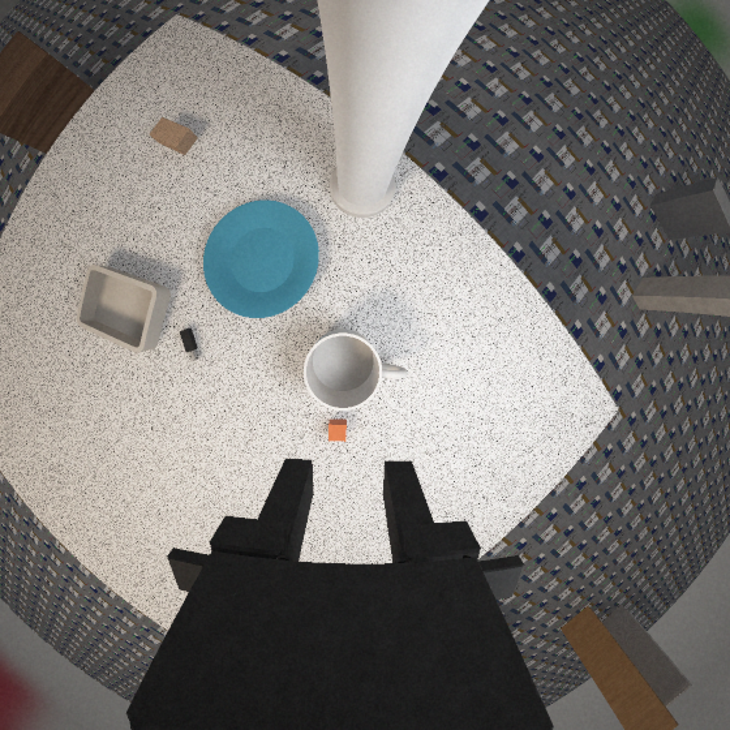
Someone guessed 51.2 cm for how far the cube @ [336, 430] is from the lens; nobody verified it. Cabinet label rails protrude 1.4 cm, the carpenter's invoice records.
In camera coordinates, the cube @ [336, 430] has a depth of 45.3 cm.
